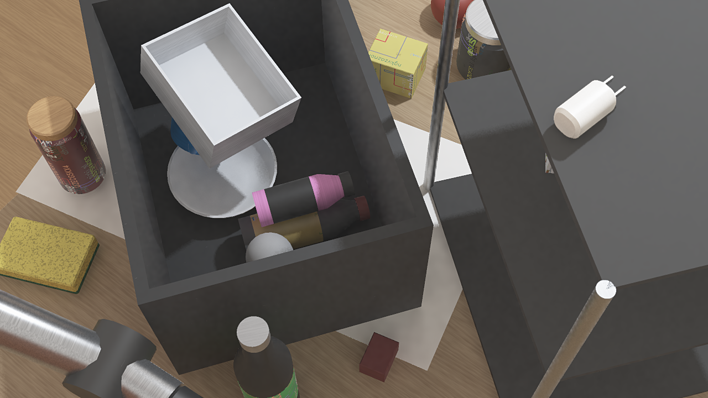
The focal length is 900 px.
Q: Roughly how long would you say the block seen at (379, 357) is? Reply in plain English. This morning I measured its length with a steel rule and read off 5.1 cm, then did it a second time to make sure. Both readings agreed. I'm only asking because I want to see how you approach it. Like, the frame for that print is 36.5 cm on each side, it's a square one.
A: 5.1 cm end to end.
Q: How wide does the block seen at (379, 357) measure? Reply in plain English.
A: 3.6 cm wide.
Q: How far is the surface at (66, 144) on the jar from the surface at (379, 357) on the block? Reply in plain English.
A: 48.1 cm
